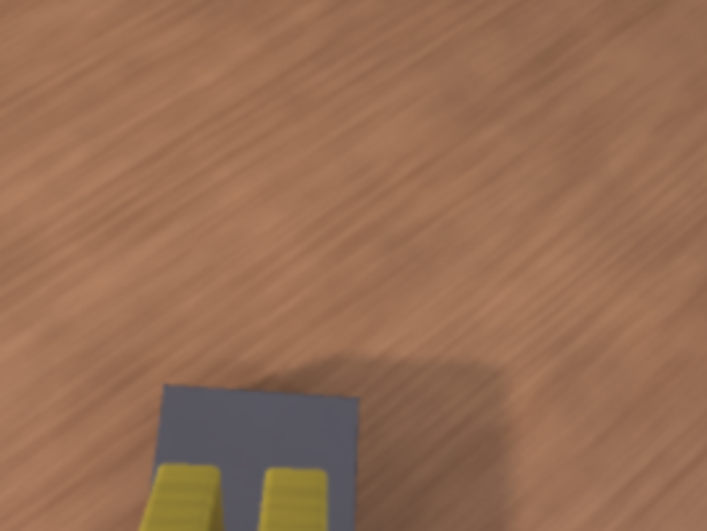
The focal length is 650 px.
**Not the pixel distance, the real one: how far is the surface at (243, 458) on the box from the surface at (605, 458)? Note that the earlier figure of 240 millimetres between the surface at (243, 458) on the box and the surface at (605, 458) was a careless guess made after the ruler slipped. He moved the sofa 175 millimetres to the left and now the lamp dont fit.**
178 millimetres

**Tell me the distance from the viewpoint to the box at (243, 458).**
248 millimetres

